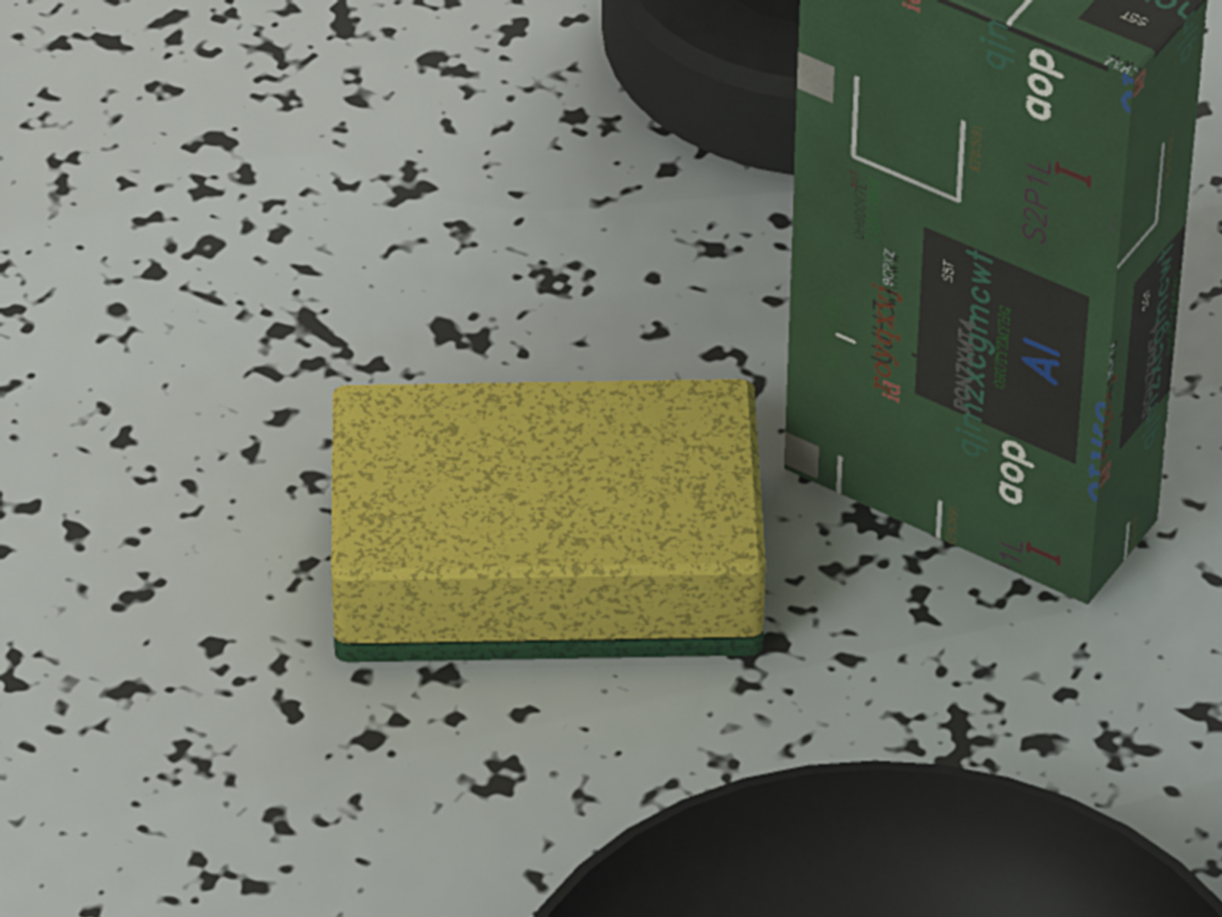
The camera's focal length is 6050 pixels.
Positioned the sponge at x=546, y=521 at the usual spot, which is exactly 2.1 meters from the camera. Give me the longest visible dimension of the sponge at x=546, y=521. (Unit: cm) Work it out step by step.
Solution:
Distance = 210.0 cm (from the question)
Endpoints: (332, 523), (761, 517)
Span in the image = √((761 − 332)² + (523 − 517)²) = 429 px
True span = distance × span in the image / focal length = 210.0 × 429 / 6050 = 14.9 cm
